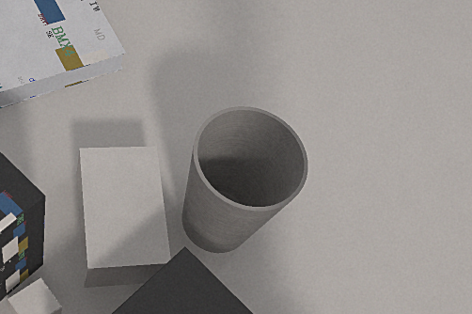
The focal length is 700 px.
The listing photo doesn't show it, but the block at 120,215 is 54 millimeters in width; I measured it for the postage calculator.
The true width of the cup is 68 millimeters.
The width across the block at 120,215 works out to 54 millimeters.
